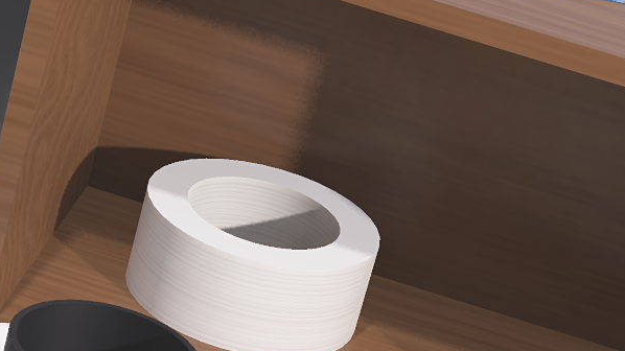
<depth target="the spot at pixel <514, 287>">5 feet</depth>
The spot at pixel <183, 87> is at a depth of 5 feet.
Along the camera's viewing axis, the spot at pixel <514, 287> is 5 feet out.
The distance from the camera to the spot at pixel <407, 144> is 5 feet.
